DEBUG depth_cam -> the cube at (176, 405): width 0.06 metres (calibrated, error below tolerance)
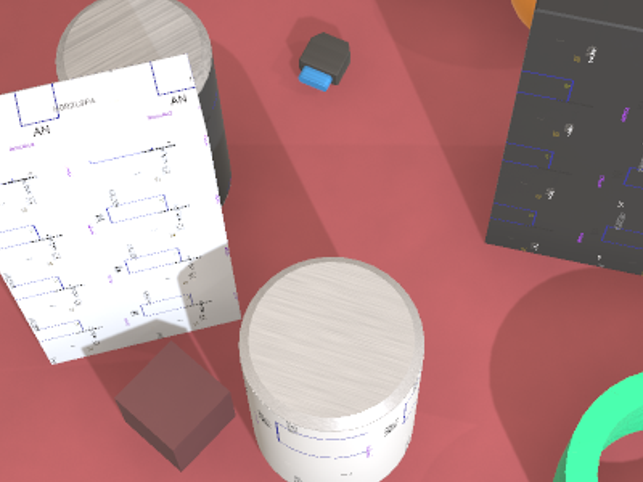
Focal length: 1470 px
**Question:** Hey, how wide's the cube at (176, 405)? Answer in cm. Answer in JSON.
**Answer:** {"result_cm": 6}

